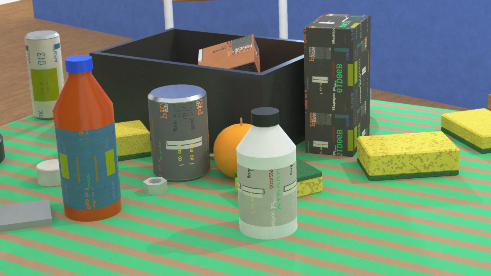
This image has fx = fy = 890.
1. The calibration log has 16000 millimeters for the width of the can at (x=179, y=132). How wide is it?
Roughly 72 millimeters. The 16000 millimeters figure must have the wrong number or unit.
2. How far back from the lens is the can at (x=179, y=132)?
1100 millimeters.
